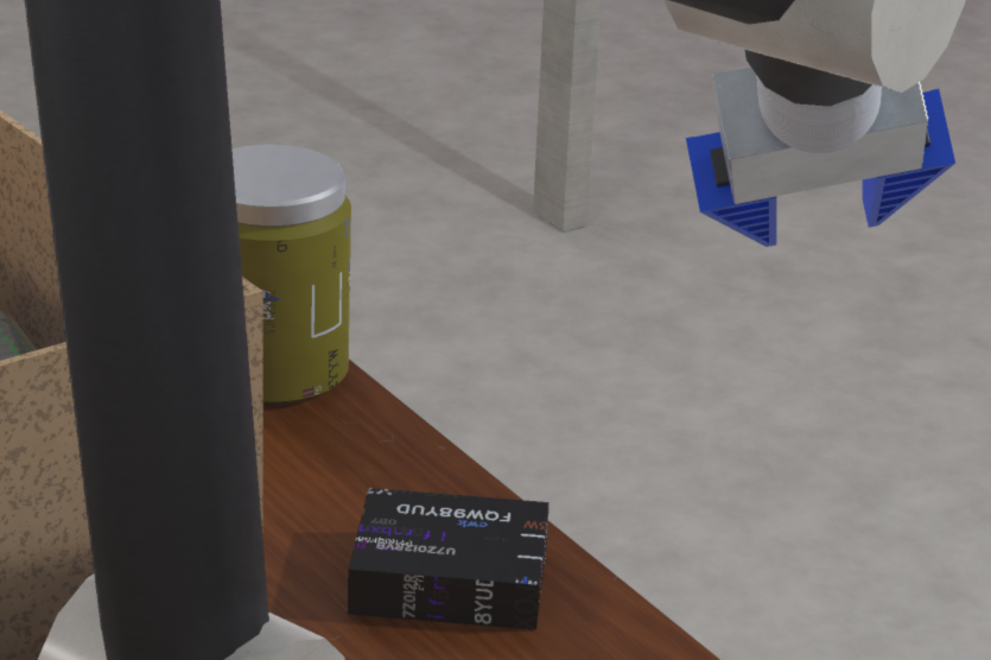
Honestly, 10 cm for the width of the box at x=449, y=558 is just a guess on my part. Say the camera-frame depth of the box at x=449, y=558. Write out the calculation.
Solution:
Actual size: about 9.0 cm
Edge pixels: (353, 550), (543, 566)
Apparent size = sqrt((543 - 353)^2 + (566 - 550)^2) = 191 px
Focal length: about 2570 px
Depth = focal length * actual size / apparent size = 2570 * 9.0 / 191 = 121.1 cm
